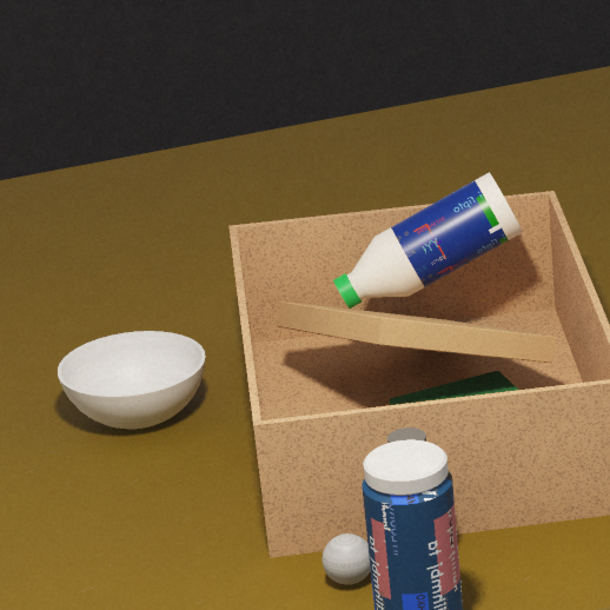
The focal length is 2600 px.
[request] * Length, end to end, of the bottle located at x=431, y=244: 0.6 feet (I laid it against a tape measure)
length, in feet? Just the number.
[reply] 0.6
